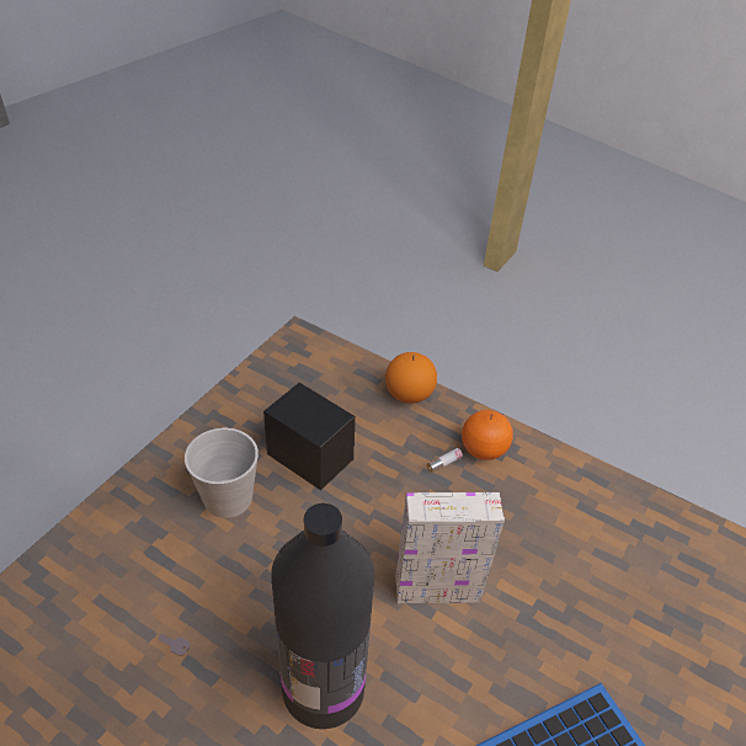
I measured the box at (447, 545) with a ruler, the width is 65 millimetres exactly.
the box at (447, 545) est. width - 65 millimetres
